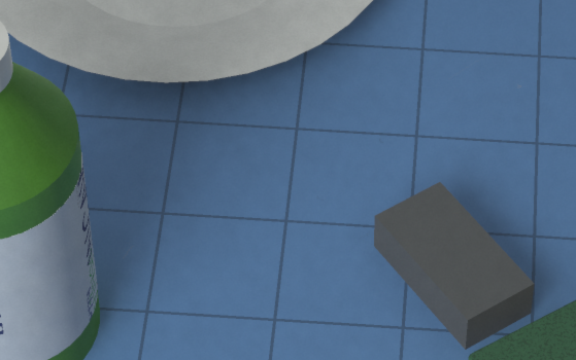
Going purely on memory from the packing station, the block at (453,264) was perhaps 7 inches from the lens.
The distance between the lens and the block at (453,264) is 33 inches.
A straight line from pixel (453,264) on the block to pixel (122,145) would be 6 inches long.
